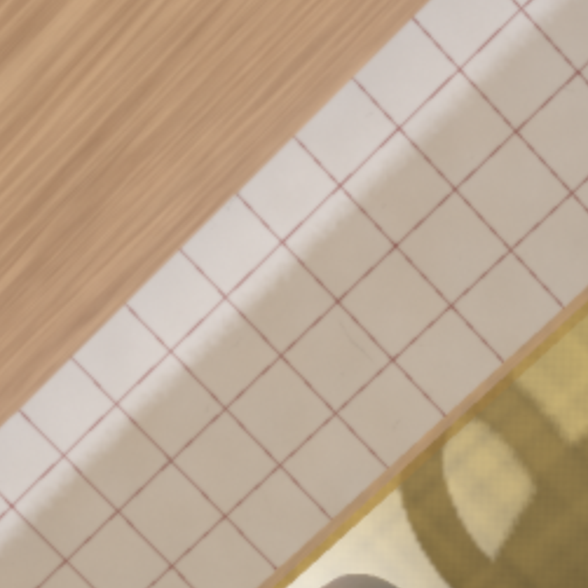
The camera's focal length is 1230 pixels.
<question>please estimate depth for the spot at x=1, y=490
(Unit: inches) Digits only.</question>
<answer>37.5</answer>
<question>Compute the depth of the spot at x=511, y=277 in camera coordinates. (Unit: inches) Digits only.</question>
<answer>34.5</answer>
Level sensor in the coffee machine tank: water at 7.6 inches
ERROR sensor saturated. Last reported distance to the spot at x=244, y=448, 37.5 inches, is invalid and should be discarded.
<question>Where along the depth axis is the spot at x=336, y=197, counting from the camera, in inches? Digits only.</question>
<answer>35.2</answer>
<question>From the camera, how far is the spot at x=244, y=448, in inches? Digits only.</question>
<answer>36.1</answer>
